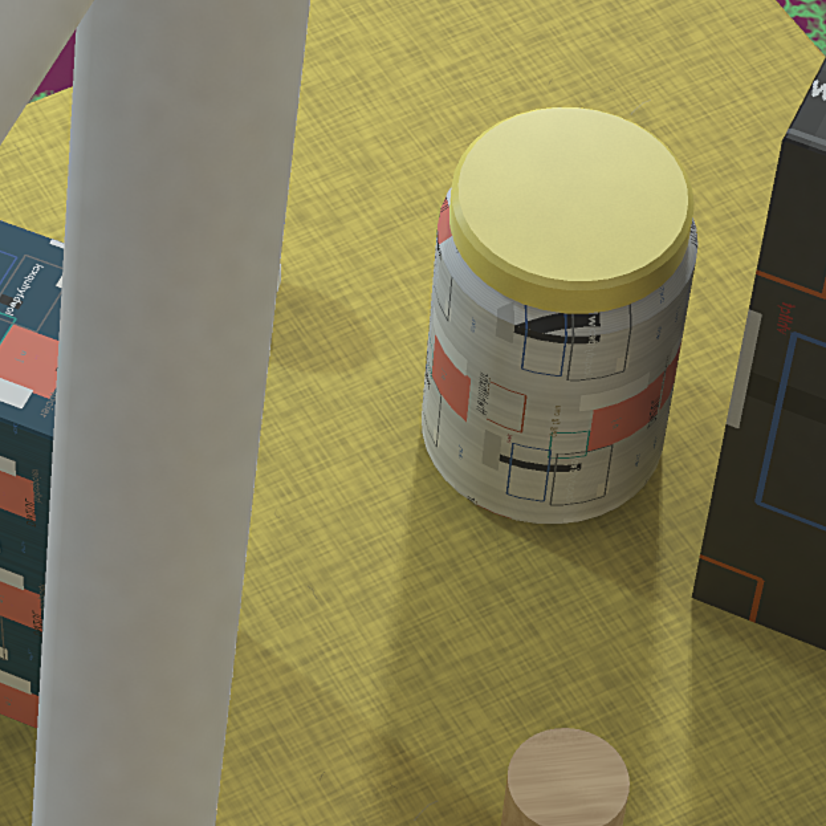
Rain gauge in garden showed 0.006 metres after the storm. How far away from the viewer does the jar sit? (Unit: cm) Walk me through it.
Actual size: about 7.8 cm
Edge pixels: (431, 297), (682, 333)
Apparent size = sqrt((682 - 431)^2 + (333 - 297)^2) = 254 px
Focal length: about 3470 px
Distance = focal length * actual size / apparent size = 3470 * 7.8 / 254 = 106.6 cm
